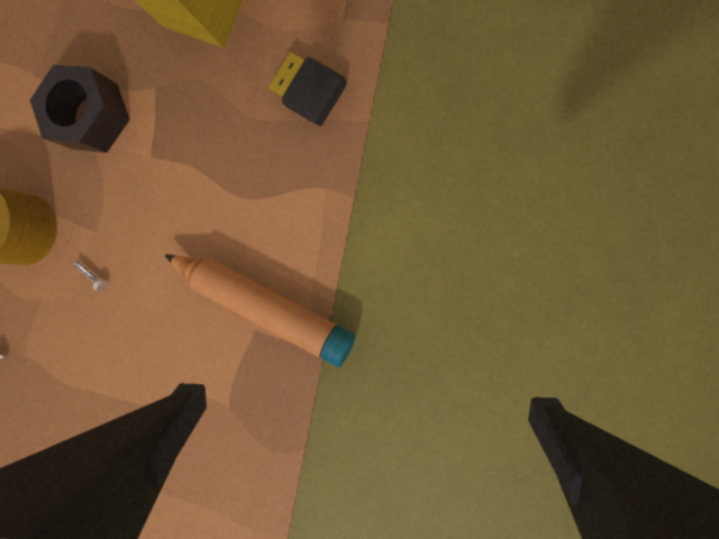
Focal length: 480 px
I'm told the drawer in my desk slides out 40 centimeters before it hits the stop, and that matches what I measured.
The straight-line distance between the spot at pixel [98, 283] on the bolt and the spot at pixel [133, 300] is 1.9 centimeters.
